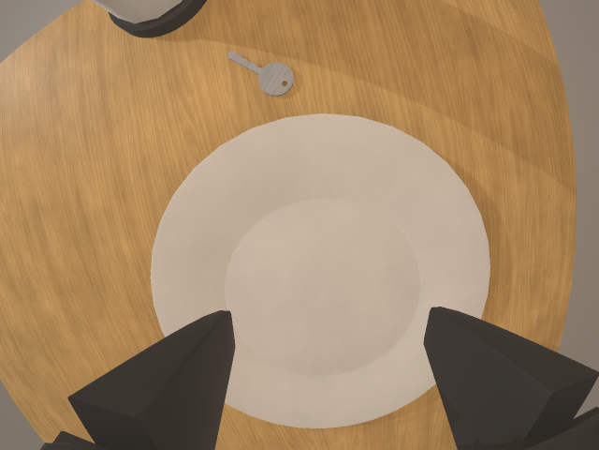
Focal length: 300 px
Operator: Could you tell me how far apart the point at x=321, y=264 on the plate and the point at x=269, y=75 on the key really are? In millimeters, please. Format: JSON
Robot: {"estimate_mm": 141}
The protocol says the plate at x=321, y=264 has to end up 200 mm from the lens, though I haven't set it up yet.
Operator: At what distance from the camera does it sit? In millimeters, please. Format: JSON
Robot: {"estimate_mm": 220}
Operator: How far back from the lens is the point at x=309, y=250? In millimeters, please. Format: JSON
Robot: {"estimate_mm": 218}
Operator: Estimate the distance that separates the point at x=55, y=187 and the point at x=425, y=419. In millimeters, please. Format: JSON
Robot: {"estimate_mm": 440}
